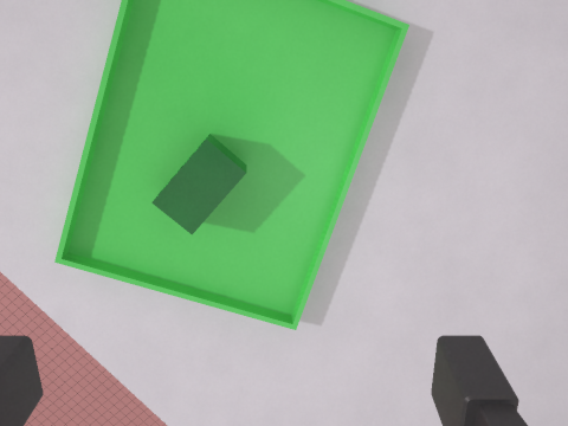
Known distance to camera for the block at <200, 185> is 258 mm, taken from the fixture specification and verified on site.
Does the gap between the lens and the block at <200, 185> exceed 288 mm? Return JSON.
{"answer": false}
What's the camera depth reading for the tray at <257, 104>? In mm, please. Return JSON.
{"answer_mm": 276}
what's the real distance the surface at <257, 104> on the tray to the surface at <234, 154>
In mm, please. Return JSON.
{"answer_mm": 28}
